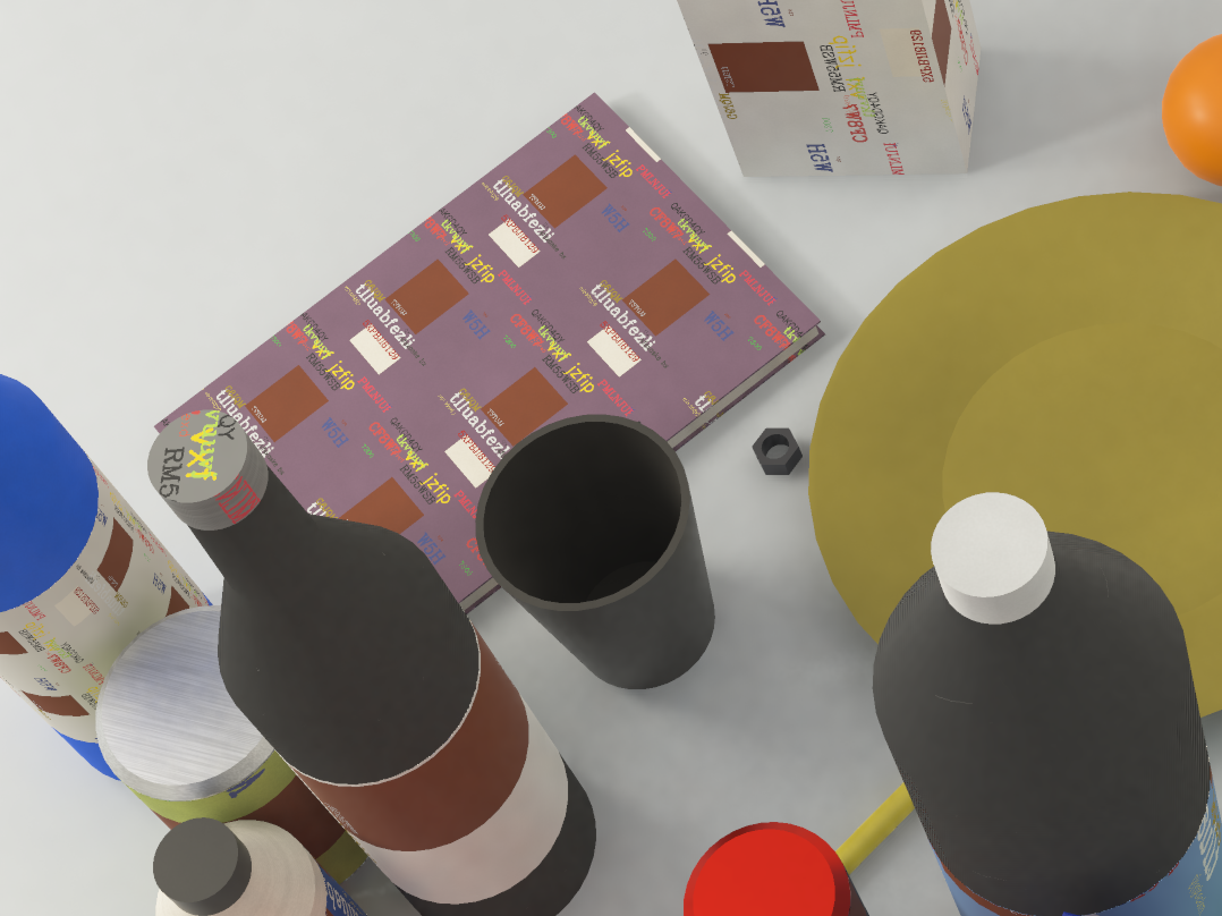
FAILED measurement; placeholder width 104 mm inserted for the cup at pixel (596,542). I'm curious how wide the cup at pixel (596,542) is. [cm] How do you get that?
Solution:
Depth ≈ 104.7 cm
Edge pixels: (539, 622), (684, 469)
Apparent size = √((684 - 539)² + (622 - 469)²) = 211 px
Focal length ≈ 2980 px
Real size = depth · apparent size / focal length = 104.7 · 211 / 2980 = 7.4 cm
